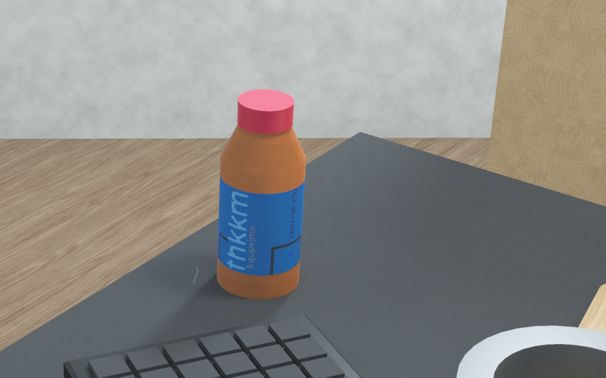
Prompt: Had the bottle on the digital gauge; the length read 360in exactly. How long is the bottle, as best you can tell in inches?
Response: That 360in doesn't fit this picture. I'd estimate 4.5in.

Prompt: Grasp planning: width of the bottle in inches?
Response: 1.8in

